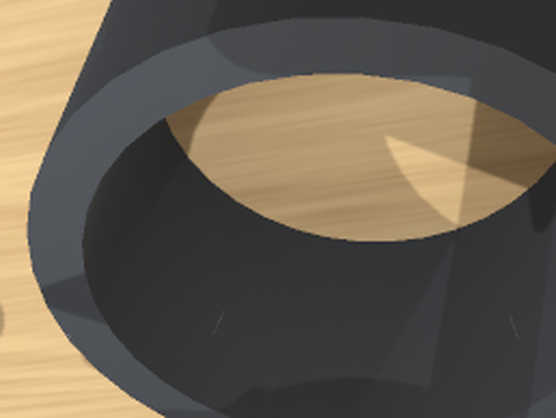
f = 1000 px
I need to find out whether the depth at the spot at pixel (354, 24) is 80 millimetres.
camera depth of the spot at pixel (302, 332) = 183 millimetres
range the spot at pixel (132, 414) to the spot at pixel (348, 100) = 116 millimetres
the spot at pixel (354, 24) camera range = 110 millimetres
